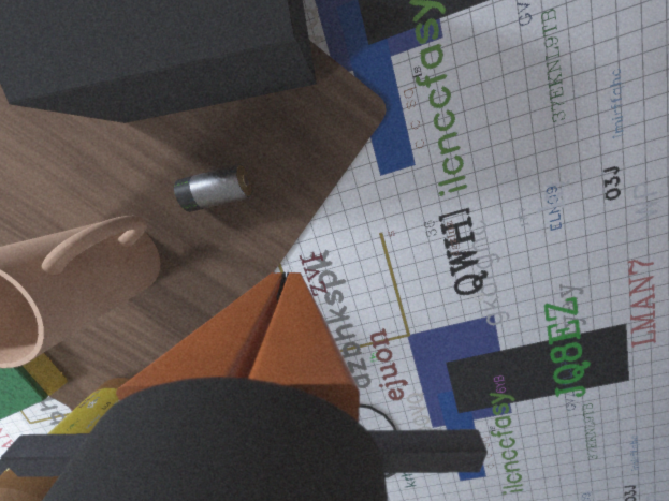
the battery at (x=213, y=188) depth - 0.22 m
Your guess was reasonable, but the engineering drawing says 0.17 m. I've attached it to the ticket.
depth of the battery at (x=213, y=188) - 0.17 m
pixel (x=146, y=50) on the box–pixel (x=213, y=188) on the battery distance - 0.07 m
